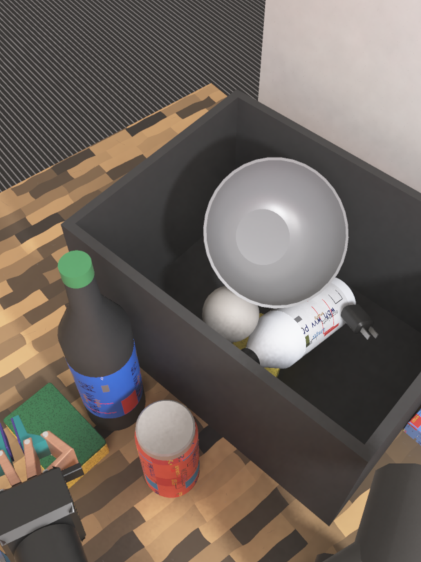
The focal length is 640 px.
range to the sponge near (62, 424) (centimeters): 76
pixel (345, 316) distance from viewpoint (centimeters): 79
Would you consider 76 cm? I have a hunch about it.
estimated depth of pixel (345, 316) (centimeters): 79
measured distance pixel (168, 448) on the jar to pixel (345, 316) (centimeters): 28
